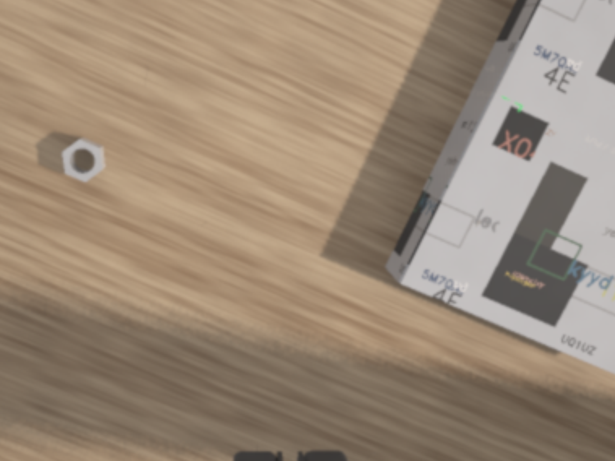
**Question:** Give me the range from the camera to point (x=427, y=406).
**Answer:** 395 mm.

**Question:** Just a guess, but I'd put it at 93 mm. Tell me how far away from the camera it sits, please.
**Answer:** 395 mm.

